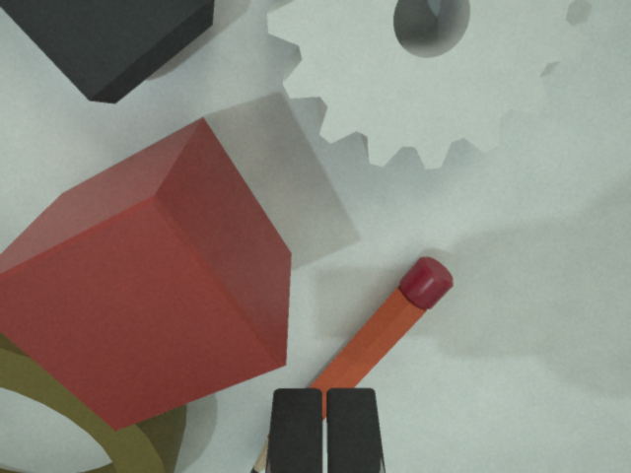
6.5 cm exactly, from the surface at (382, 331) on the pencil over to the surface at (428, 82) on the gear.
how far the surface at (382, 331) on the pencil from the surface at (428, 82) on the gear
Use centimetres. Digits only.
6.5
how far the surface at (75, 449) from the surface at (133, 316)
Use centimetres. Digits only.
11.1
